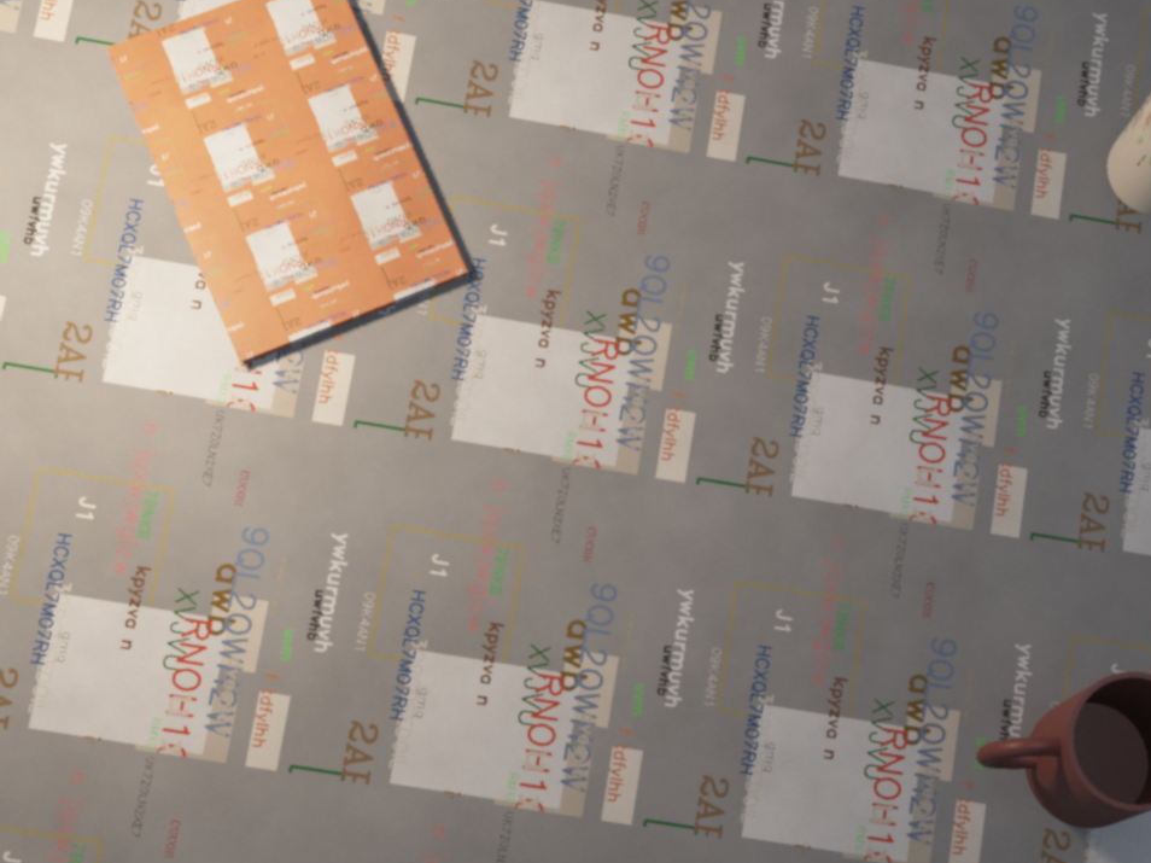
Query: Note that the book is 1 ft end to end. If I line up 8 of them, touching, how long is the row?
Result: Going by the figure you gave, it's 8 ft.
